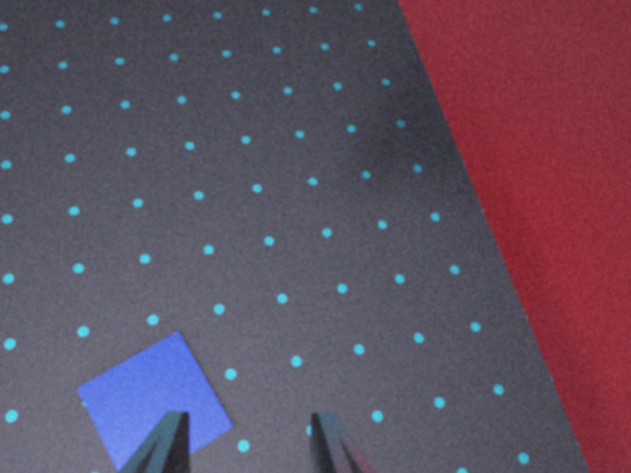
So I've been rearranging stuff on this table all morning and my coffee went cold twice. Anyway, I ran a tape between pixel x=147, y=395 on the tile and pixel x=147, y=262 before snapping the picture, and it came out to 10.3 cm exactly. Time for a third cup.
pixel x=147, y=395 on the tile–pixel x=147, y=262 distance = 10.3 cm
